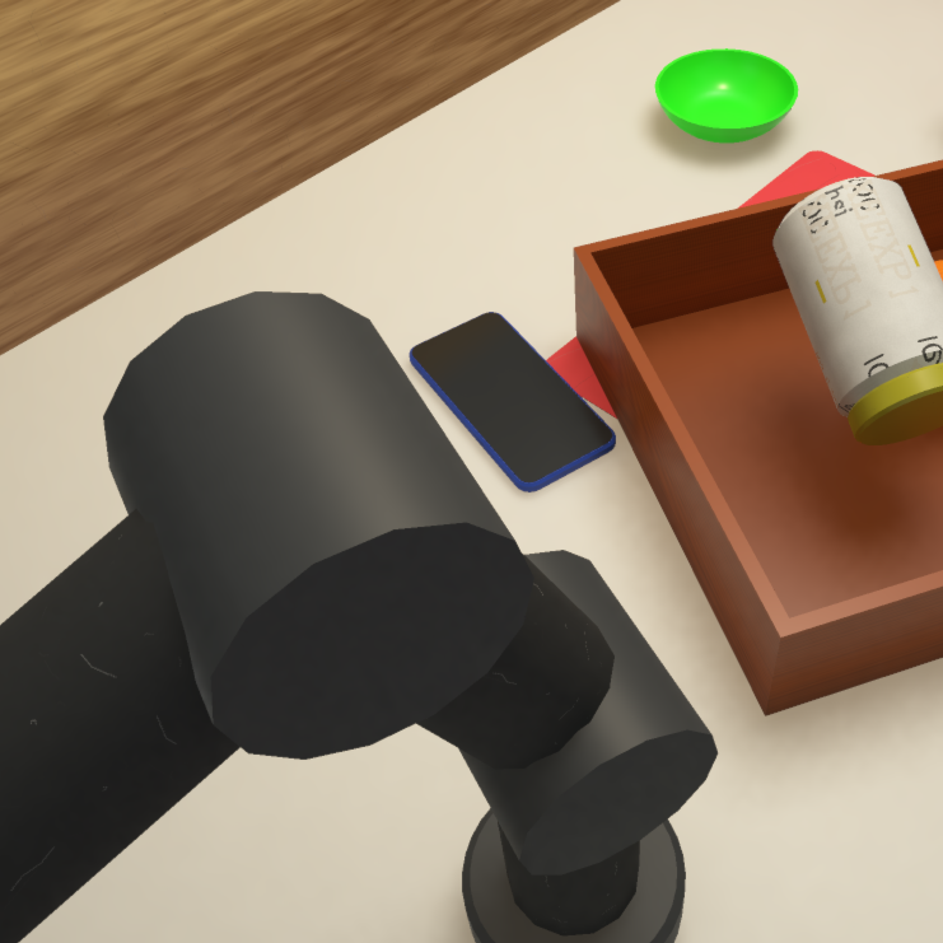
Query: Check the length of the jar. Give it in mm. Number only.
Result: 143
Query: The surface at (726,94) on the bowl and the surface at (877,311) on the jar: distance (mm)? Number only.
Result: 413
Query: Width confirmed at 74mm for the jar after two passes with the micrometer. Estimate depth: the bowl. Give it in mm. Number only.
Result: 964
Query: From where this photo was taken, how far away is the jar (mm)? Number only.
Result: 620
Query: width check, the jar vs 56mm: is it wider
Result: yes
